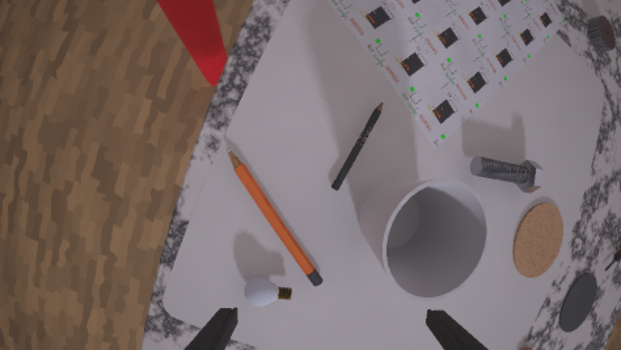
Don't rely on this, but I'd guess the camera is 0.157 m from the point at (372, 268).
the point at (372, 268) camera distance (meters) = 0.308
